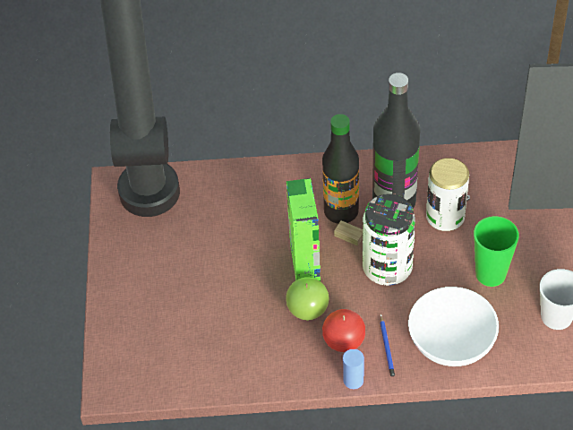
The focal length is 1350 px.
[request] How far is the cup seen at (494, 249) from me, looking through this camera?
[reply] The depth is 220 cm.
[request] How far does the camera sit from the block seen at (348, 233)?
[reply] The depth is 226 cm.
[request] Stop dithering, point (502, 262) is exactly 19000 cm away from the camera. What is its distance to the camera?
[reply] I think there's been a mix-up: it looks like 214 cm, not 19000 cm.
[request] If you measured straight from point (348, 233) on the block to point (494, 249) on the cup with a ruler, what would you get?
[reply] They're about 25 cm apart.
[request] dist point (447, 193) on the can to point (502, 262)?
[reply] Around 15 cm.
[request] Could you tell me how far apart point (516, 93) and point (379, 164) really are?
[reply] They're about 122 cm apart.
